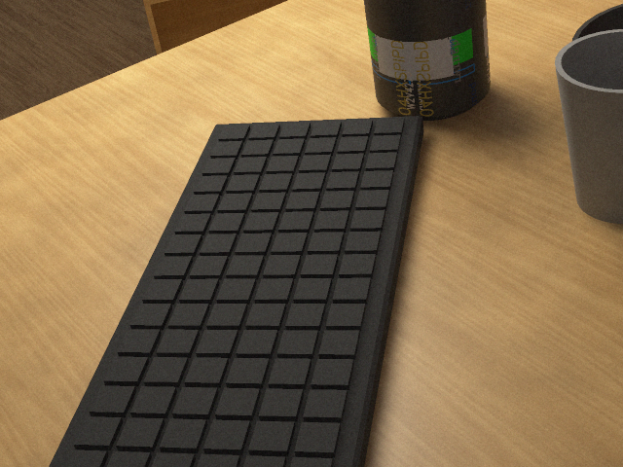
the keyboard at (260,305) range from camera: 50 cm
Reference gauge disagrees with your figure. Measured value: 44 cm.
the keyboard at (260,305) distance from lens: 44 cm
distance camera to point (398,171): 51 cm
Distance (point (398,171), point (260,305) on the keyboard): 11 cm
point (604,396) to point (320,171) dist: 19 cm
